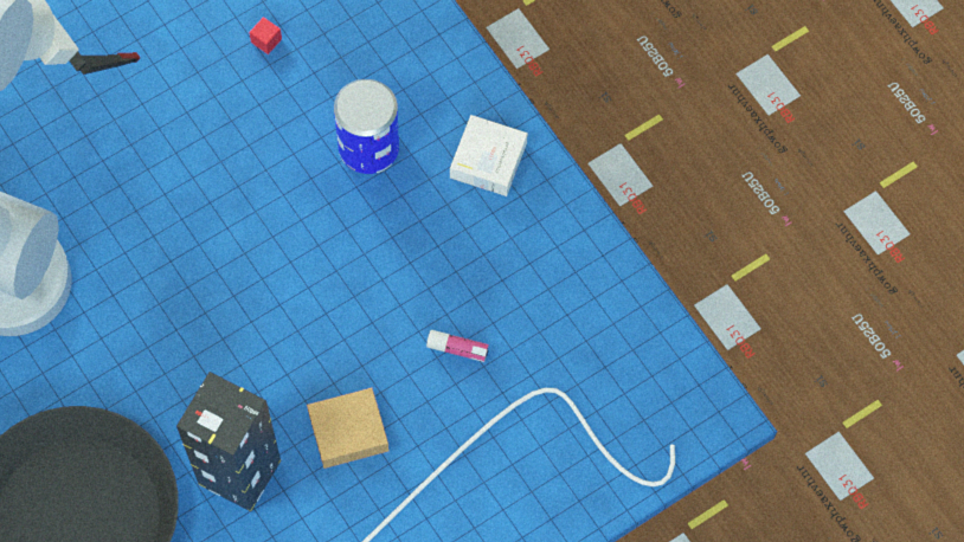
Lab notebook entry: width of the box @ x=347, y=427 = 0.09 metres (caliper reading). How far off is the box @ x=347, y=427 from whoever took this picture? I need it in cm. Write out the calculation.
Actual size = 9.0 cm (your figure)
Opposite edges: (316, 436), (381, 419)
Size in the image = sqrt((381 - 316)^2 + (436 - 419)^2) = 67 px
Focal length: about 2110 px
Distance from the camera = focal length * actual size / size in the image = 2110 * 9.0 / 67 = 283.4 cm
